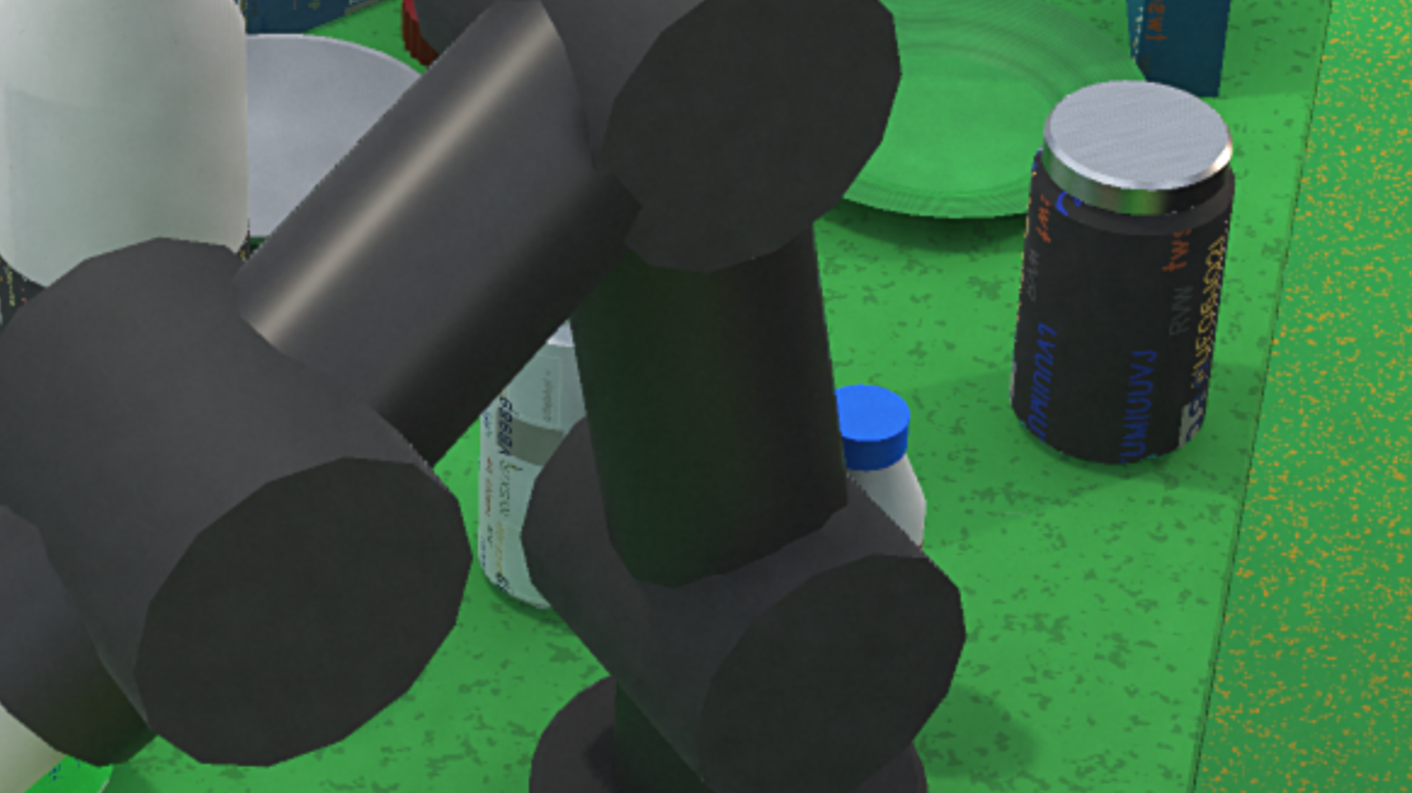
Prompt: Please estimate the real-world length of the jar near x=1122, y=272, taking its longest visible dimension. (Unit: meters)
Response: 0.14

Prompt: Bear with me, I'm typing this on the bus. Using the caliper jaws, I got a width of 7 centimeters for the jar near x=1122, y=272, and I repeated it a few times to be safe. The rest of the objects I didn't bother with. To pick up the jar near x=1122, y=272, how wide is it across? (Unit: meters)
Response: 0.07

